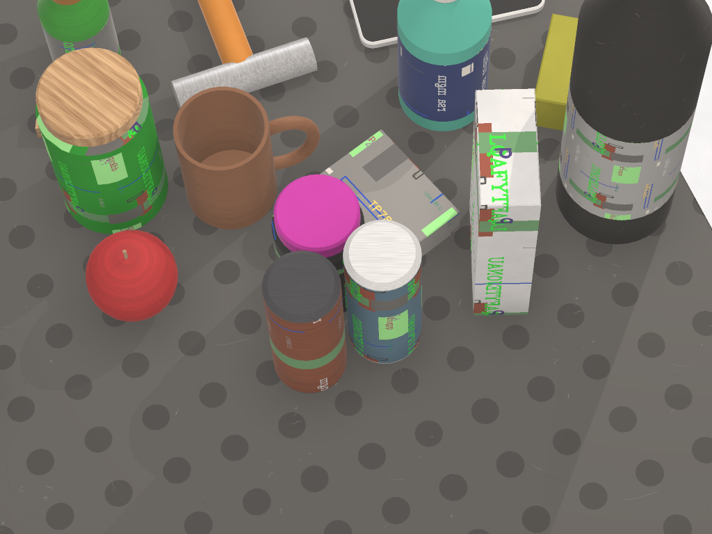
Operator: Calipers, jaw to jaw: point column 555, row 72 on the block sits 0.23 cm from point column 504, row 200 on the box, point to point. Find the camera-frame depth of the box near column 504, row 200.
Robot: 1.31 meters.
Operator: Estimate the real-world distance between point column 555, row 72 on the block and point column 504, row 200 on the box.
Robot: Roughly 0.23 meters. The 0.23 cm figure must have the wrong number or unit.
